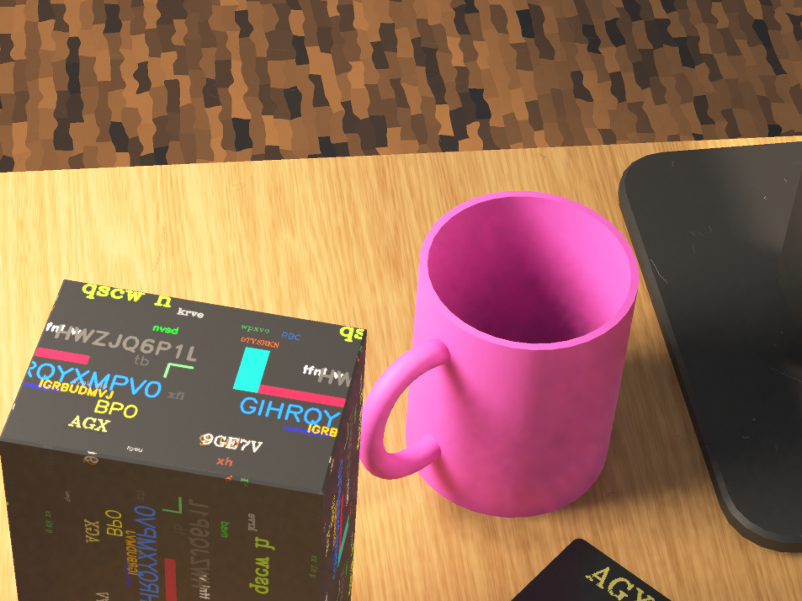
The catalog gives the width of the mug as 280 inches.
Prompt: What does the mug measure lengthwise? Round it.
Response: 5 inches.

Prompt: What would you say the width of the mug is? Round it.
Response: About 3 inches, going by the photo. Is 280 inches a typo?

